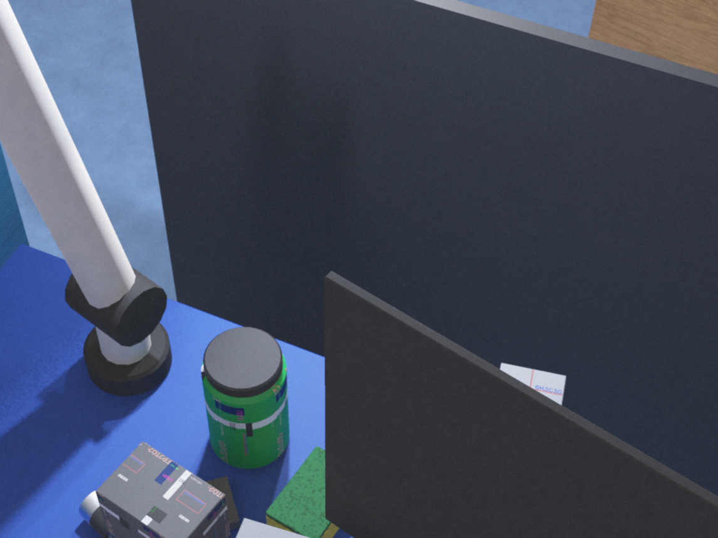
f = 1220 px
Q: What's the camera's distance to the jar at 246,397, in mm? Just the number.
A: 1168
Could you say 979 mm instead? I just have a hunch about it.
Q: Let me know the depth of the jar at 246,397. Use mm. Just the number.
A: 1168
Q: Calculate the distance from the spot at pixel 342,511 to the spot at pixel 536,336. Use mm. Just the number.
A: 689
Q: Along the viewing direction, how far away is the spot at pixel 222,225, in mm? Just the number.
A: 1823
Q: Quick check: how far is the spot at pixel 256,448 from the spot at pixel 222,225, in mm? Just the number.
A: 646
